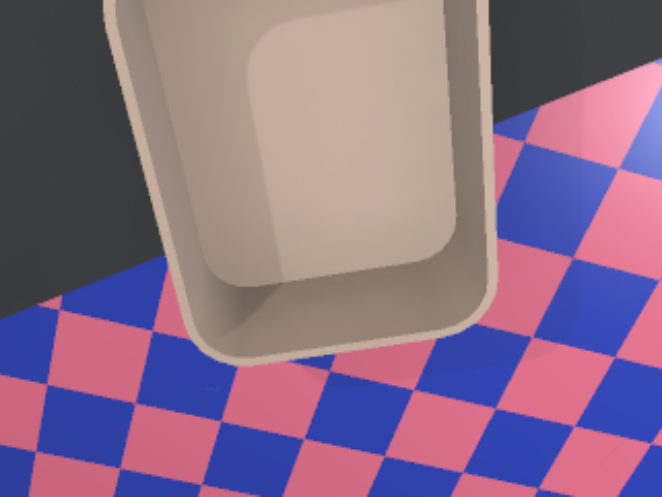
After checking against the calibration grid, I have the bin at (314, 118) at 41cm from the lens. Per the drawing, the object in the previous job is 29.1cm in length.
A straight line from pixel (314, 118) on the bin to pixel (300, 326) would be 10.4cm long.
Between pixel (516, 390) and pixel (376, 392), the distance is 8.5cm.
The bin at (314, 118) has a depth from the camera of 41cm.
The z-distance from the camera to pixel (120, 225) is 43.1cm.
